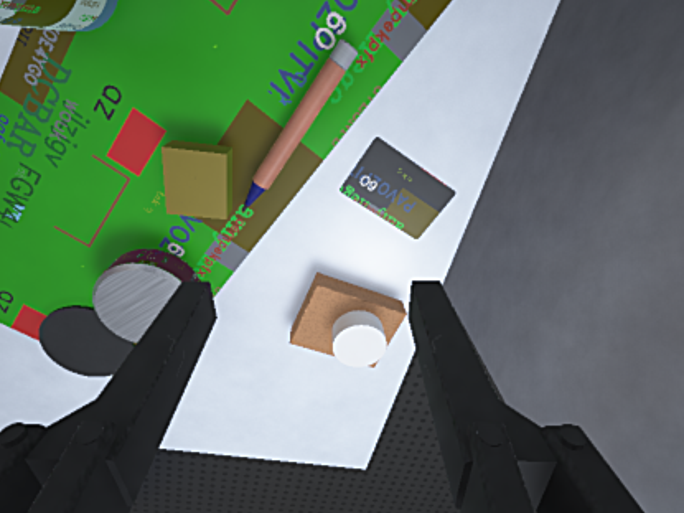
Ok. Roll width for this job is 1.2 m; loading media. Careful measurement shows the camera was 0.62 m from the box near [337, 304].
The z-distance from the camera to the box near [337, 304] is 0.62 m.
